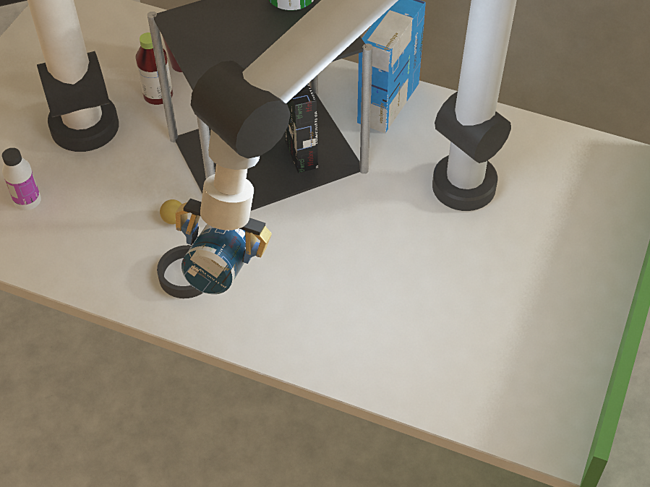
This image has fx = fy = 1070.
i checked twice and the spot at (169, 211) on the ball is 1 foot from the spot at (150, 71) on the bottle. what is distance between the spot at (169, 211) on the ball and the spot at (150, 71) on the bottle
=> It comes to 1 foot.
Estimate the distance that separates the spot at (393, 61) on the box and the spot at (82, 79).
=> I get 2 feet.
